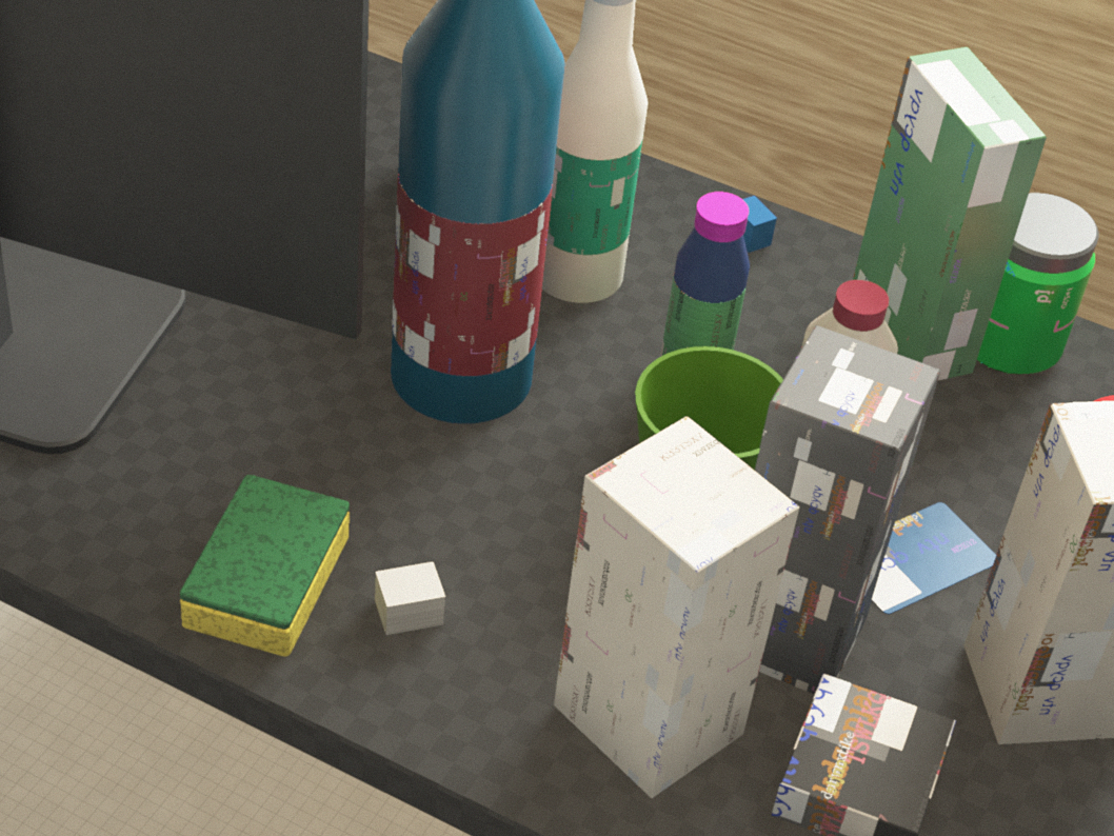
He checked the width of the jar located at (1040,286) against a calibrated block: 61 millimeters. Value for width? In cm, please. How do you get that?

Actual span = 6.1 cm (your figure)
No estimate is needed, so the answer is 6.1 cm.
